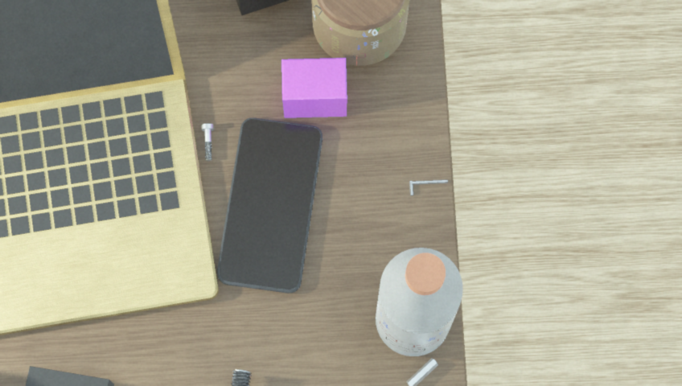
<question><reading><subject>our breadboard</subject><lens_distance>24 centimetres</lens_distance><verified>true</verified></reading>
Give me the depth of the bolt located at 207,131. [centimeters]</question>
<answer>Approximately 133.7 centimetres</answer>
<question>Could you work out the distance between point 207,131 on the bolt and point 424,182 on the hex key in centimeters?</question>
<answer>Approximately 20 centimetres</answer>
